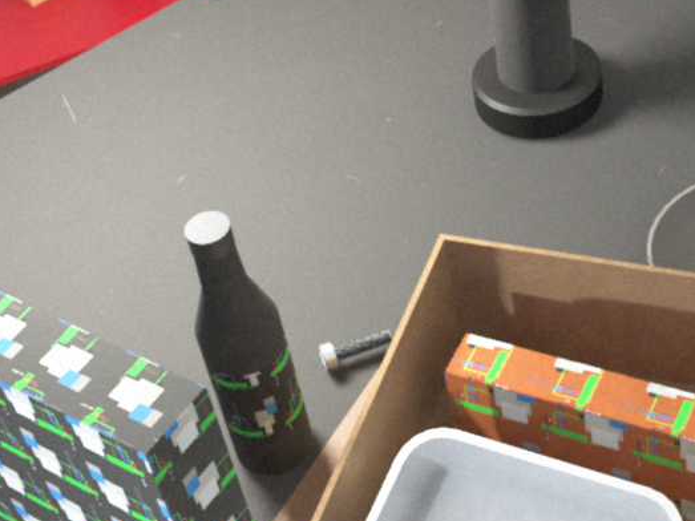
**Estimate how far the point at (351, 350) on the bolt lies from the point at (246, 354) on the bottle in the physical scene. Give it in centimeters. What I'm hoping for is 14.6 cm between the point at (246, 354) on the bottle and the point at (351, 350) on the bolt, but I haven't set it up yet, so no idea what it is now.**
16.5

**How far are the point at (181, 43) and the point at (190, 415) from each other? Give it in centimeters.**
77.7

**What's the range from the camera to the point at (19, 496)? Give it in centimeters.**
99.6

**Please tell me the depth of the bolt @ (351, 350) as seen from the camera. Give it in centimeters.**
122.3

